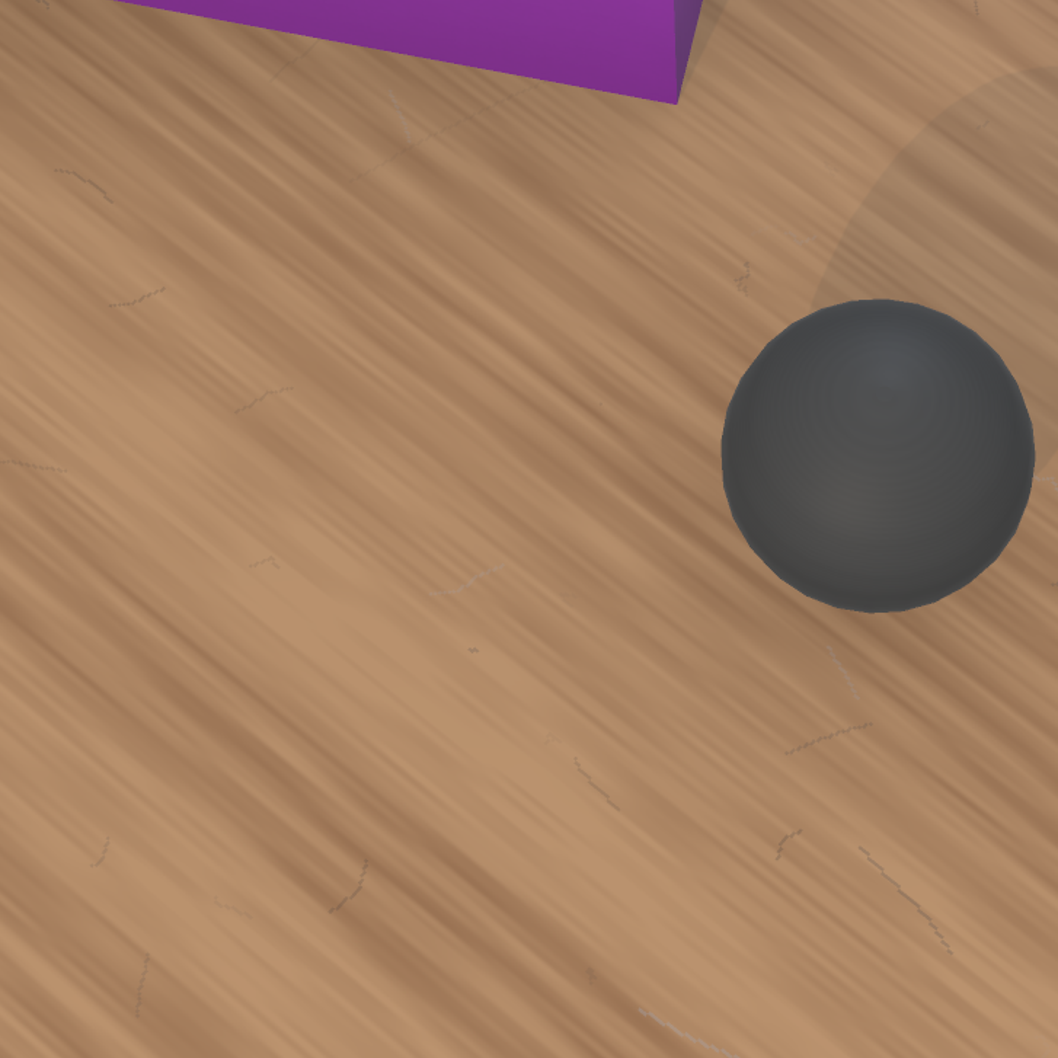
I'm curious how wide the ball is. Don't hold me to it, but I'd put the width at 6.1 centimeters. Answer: approximately 3.9 centimeters
